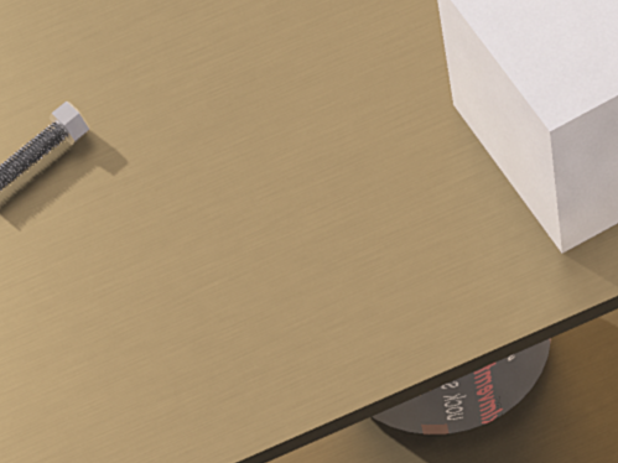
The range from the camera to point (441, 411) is 30.2 in.
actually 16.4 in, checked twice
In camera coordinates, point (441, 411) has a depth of 16.4 in.
